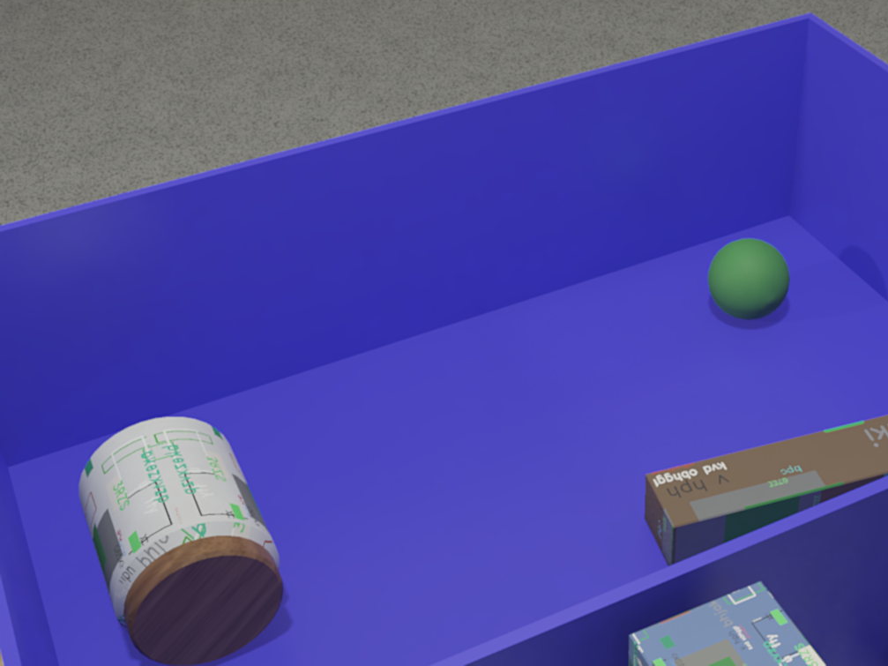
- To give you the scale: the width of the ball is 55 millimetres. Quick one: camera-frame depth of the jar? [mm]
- 688 millimetres
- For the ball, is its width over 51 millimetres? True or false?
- true
